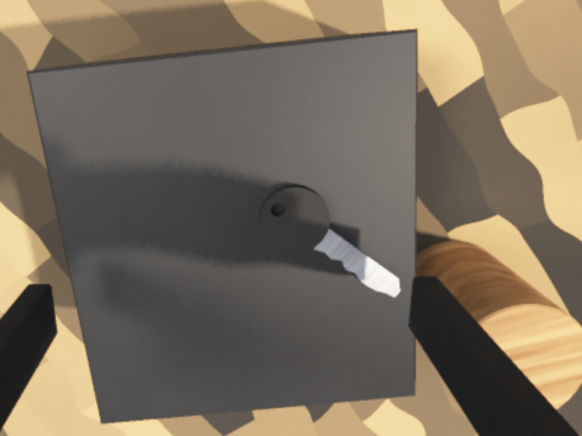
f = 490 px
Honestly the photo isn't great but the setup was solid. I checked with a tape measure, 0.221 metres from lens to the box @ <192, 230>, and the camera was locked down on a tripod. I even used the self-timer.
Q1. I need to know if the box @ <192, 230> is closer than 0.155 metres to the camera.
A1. No

